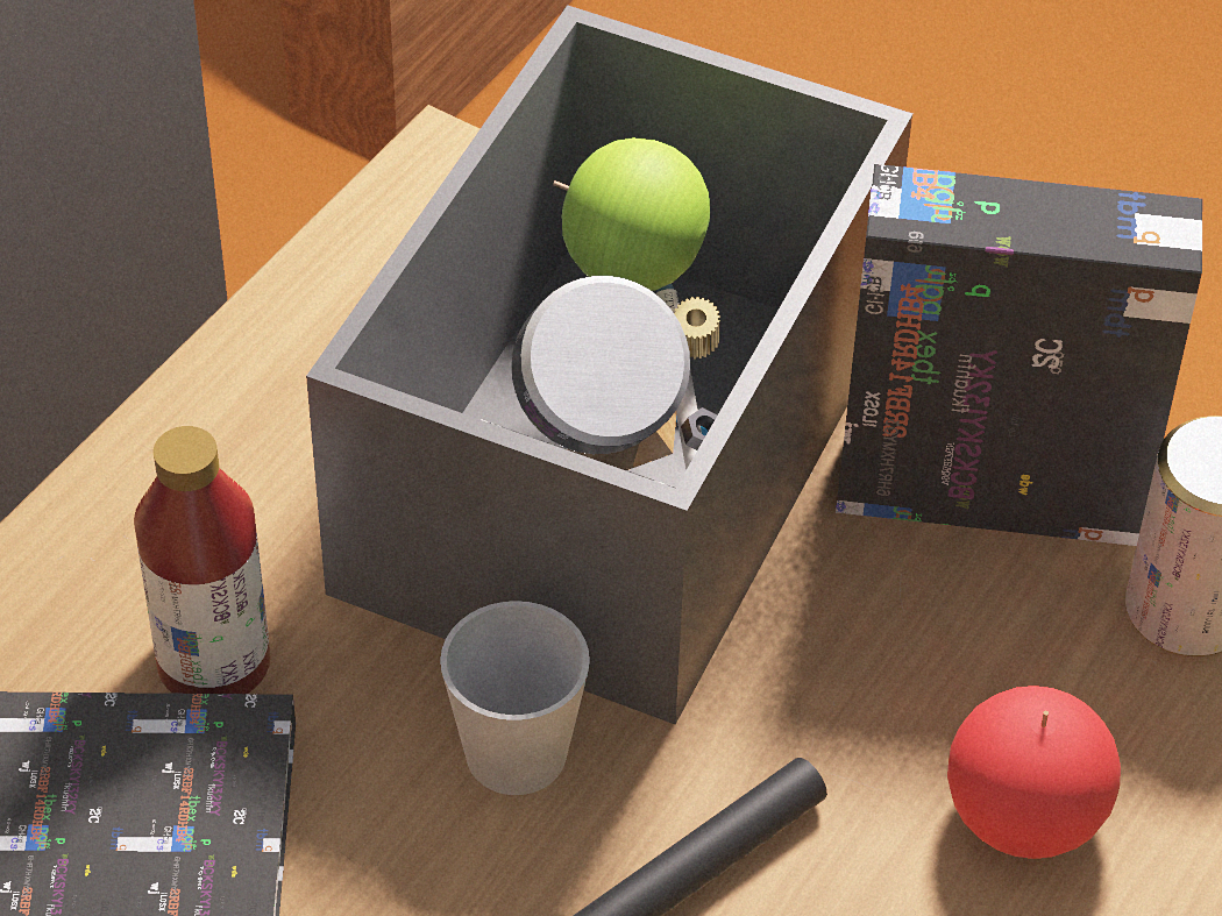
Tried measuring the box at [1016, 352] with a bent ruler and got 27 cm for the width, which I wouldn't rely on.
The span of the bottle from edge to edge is 6 cm.
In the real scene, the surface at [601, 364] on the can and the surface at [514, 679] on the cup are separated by 17 cm, point to point.
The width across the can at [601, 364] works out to 9 cm.
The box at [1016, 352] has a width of 16 cm.
